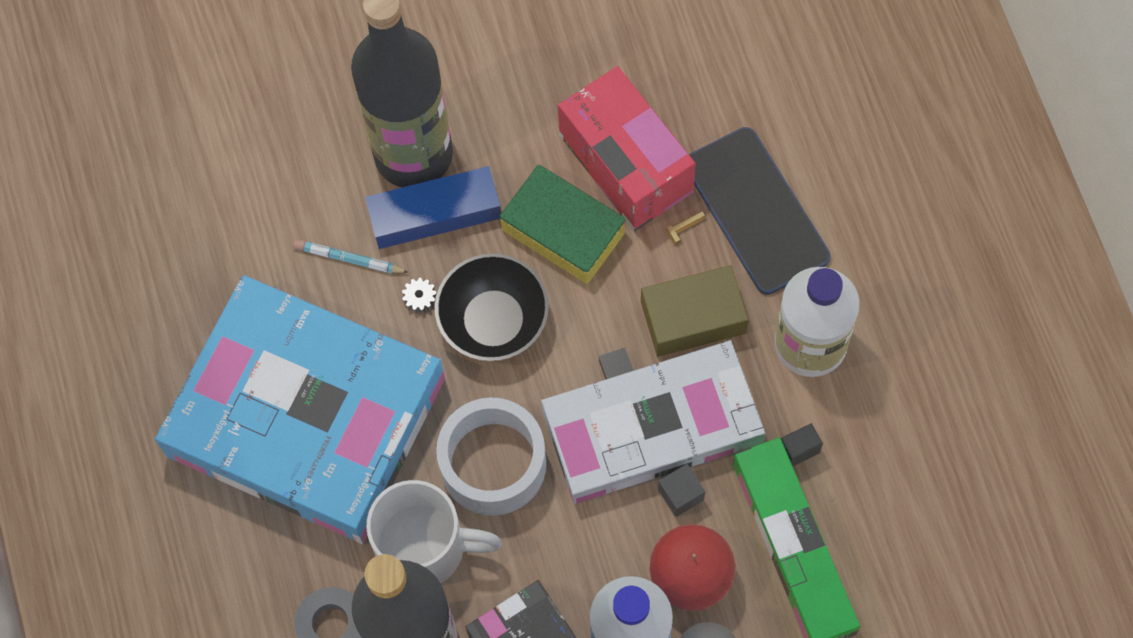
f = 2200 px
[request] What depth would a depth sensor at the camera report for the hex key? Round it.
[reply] 2.1 m
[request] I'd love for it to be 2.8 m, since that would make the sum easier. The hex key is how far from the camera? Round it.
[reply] 2.1 m
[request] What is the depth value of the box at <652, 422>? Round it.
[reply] 2 m
